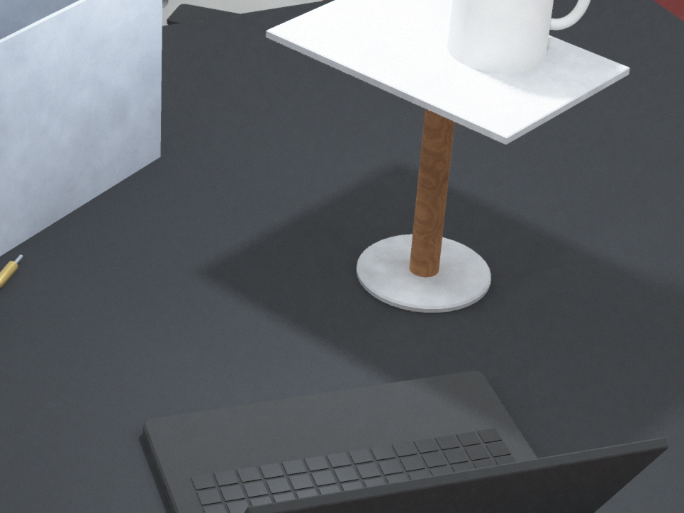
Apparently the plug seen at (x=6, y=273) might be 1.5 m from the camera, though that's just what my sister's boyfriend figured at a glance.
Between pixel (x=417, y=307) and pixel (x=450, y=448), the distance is 0.2 m.
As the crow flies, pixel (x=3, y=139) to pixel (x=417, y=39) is 0.4 m.
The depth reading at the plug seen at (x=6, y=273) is 1.7 m.
